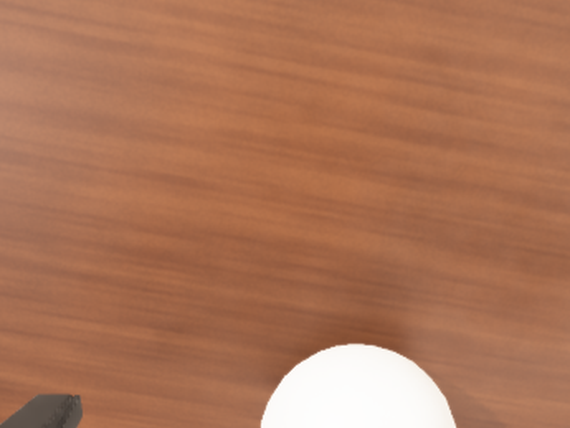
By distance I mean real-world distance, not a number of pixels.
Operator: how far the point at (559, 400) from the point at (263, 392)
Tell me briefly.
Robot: 69 mm
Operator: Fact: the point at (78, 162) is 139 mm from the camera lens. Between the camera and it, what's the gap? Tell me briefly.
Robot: The stated value is 139 mm.
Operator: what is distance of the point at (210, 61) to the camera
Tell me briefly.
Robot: 131 mm from the camera.
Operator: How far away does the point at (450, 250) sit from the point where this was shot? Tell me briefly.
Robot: Depth: 142 mm.
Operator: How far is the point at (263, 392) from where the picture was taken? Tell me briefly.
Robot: Depth: 155 mm.
